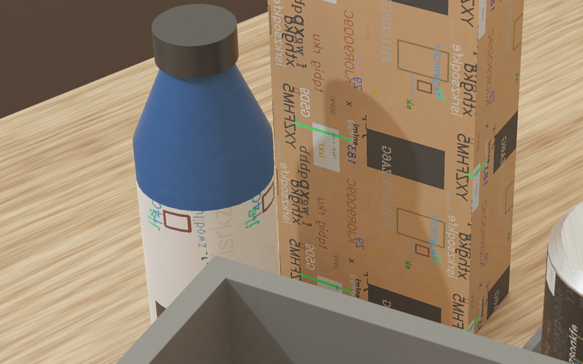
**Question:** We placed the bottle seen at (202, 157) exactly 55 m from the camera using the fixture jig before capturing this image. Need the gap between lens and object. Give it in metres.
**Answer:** About 0.594 m, going by the photo. Is 55 m a typo?

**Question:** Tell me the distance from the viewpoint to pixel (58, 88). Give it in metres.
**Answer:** 0.979 m

